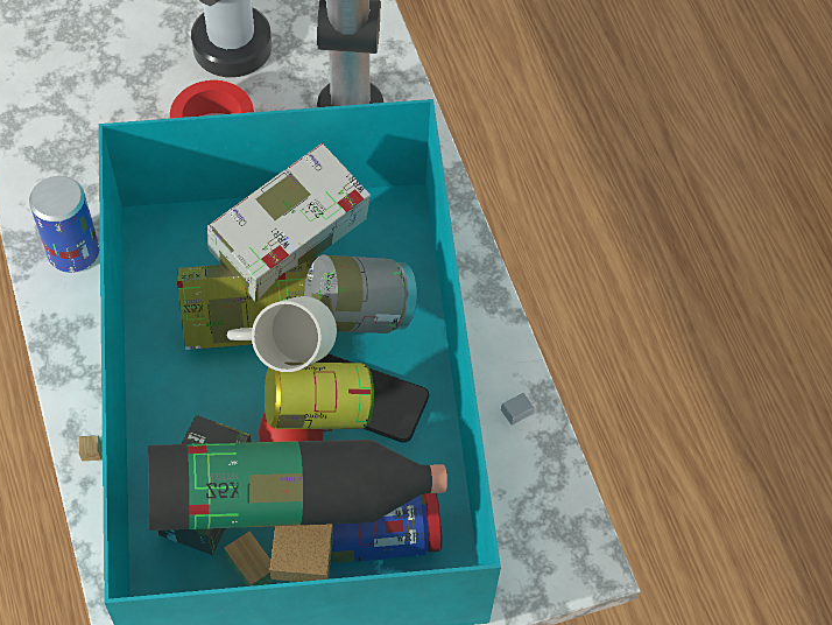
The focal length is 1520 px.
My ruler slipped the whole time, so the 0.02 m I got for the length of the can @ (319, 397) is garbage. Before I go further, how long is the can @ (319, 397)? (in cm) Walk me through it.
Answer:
Depth: about 167.4 cm
Endpoints: (265, 395), (373, 395)
Apparent size = 373 - 265 = 108 px
Actual size = depth * apparent size / focal length = 167.4 * 108 / 1520 = 11.9 cm
